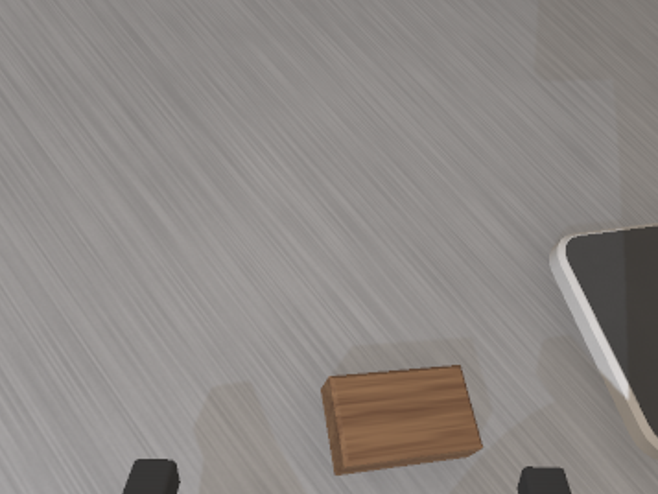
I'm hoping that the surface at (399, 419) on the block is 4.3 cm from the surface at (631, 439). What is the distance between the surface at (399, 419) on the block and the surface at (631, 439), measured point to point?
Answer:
7.6 cm
